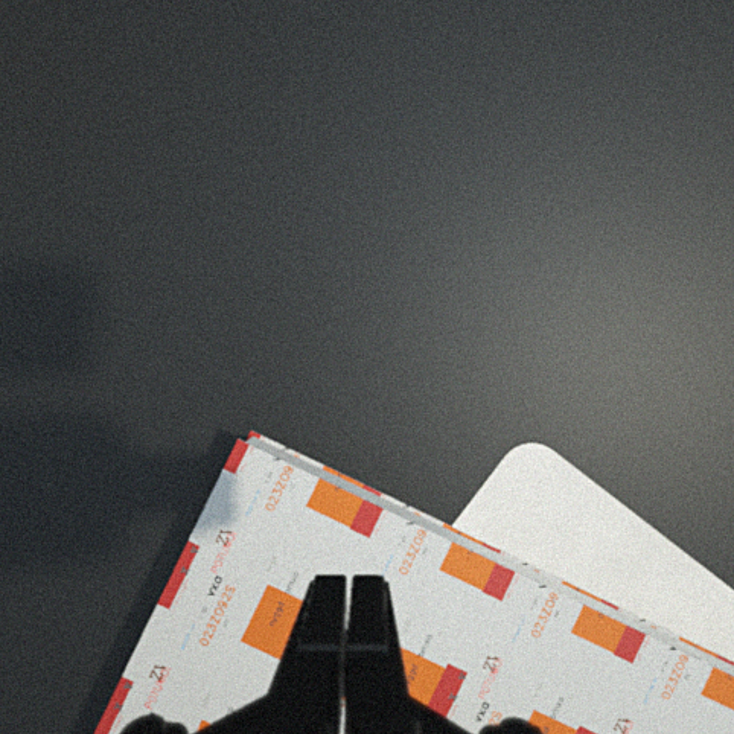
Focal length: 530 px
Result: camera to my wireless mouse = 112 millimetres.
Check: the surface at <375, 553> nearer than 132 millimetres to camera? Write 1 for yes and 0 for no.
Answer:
0
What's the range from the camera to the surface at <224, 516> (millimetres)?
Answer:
188 millimetres.
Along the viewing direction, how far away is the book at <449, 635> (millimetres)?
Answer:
190 millimetres.
